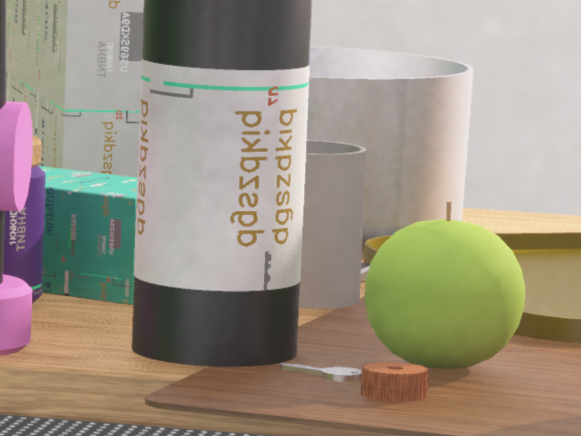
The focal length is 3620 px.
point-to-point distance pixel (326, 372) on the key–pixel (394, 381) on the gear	6 cm
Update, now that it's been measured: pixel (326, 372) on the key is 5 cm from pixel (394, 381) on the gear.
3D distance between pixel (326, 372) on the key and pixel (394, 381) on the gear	5 cm
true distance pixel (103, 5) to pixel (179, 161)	30 cm
